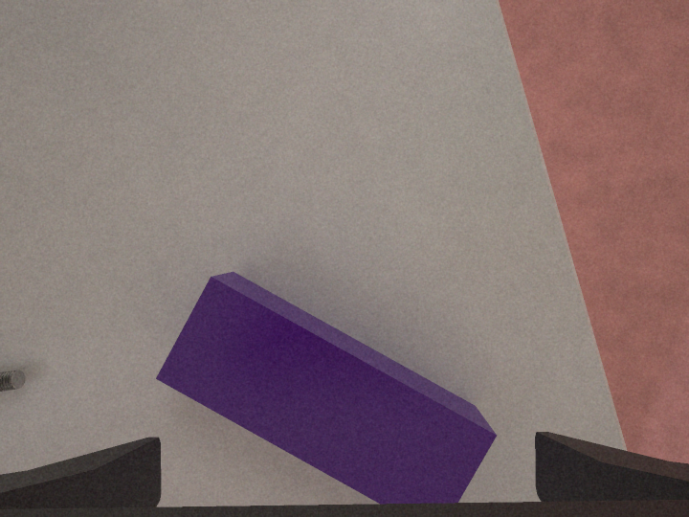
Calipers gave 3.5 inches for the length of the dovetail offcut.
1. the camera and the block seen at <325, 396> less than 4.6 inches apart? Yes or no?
no
